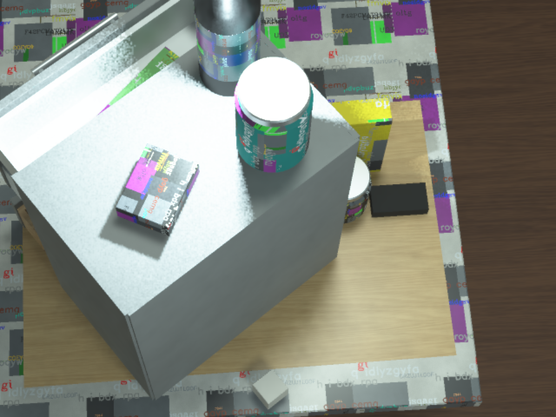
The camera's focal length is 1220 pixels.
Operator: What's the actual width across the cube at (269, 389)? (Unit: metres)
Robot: Roughly 0.04 m
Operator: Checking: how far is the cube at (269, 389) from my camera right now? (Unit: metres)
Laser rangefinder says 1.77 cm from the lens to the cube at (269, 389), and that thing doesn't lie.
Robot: That 1.77 cm doesn't fit this picture. I'd estimate 1.77 m.
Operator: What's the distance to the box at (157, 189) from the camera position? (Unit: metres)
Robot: Roughly 1.44 m
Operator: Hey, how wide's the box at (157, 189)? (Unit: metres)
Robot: Roughly 0.07 m
